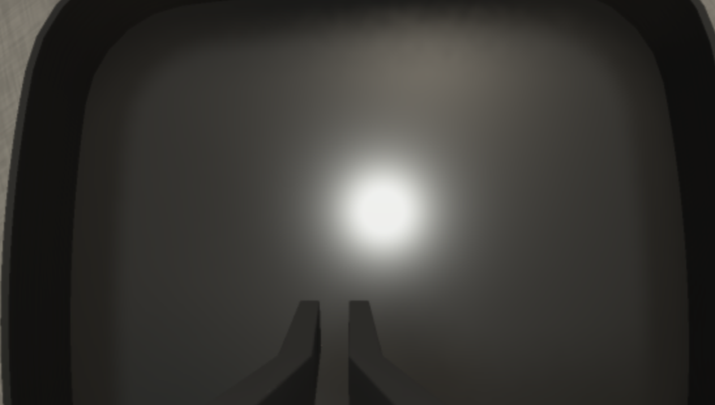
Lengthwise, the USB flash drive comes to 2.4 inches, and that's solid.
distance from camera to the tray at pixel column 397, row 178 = 7 inches
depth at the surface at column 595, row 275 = 7 inches
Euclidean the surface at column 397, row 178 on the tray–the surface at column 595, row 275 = 3 inches
